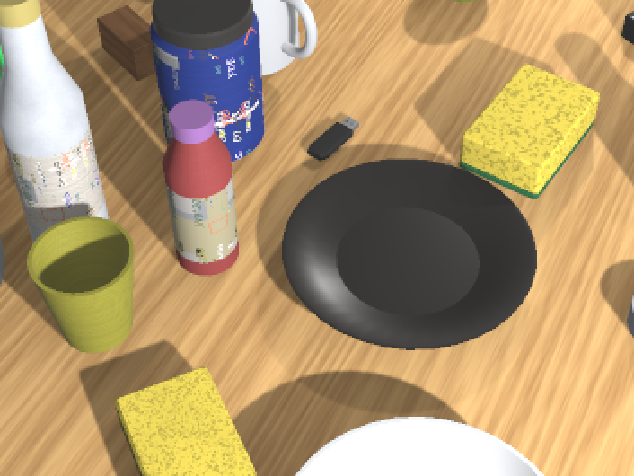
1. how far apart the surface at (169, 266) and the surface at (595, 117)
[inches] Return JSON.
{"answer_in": 15}
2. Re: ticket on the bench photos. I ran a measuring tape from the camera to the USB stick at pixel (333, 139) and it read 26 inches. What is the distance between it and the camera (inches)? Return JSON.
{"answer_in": 26}
